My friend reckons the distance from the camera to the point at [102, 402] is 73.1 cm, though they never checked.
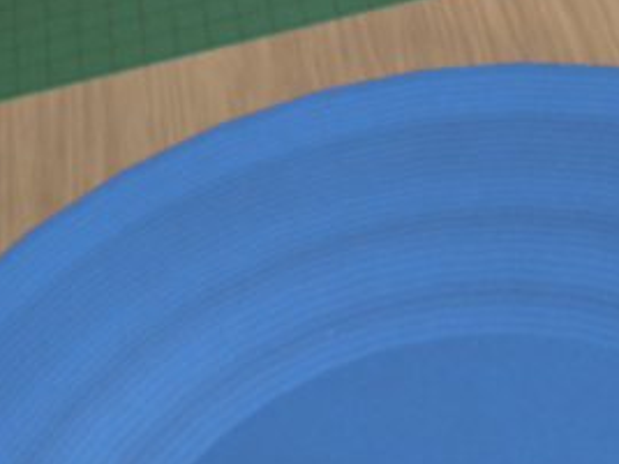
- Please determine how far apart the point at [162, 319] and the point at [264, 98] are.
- 6.7 cm
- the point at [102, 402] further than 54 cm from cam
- nope
